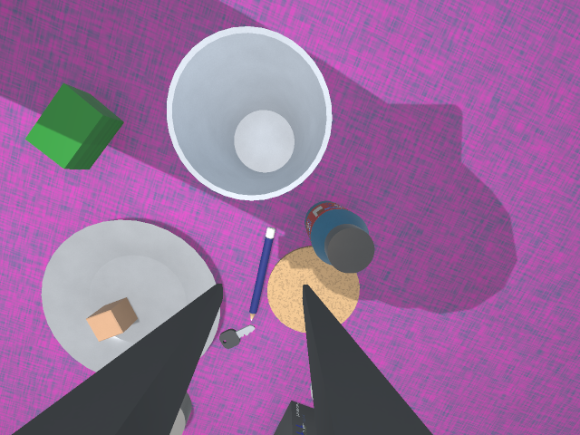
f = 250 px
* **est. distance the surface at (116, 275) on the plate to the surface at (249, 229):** 5.6 inches
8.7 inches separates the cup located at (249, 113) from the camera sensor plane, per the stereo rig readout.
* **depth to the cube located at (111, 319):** 8.9 inches
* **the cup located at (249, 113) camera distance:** 8.7 inches
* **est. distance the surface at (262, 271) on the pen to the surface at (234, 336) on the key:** 3.2 inches
